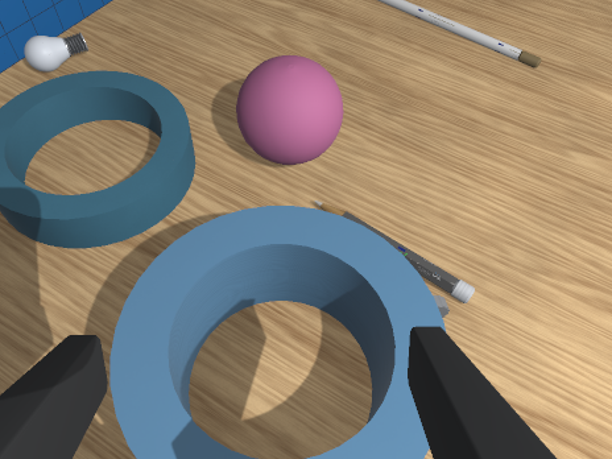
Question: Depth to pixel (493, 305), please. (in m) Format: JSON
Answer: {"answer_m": 0.232}

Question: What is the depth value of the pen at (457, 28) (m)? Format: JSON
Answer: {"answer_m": 0.349}

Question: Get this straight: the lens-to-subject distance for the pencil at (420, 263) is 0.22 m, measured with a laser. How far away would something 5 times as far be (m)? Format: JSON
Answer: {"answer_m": 1.1}

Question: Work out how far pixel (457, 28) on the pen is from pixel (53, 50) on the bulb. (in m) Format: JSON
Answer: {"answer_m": 0.252}

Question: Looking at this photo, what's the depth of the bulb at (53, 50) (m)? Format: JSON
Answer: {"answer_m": 0.28}

